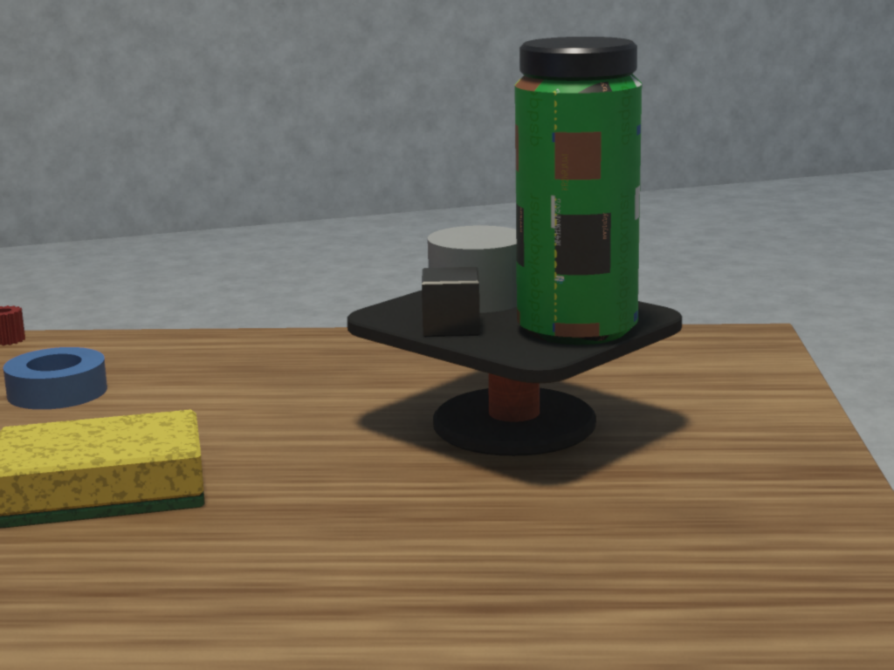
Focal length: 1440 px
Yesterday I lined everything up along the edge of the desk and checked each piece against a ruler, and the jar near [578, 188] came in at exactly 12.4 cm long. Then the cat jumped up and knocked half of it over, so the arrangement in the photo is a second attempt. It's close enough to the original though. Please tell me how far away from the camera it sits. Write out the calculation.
Actual size ≈ 12.4 cm (given)
Opposite edges: (578, 37), (578, 344)
Size in the image = 344 − 37 = 307 px
Depth = focal length × actual size / size in the image = 1440 × 12.4 / 307 = 58.2 cm
